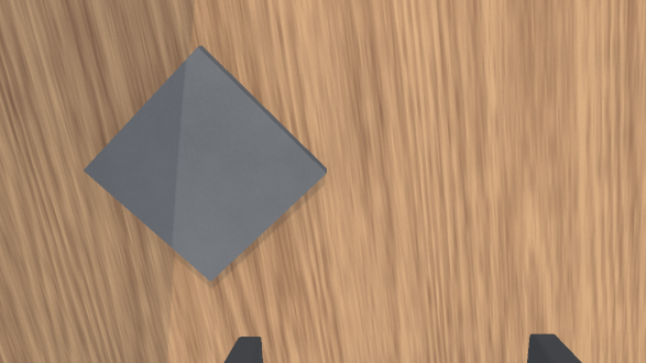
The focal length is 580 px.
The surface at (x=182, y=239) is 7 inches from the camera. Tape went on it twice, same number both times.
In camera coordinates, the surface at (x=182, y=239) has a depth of 7 inches.
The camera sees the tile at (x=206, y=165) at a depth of 7 inches.
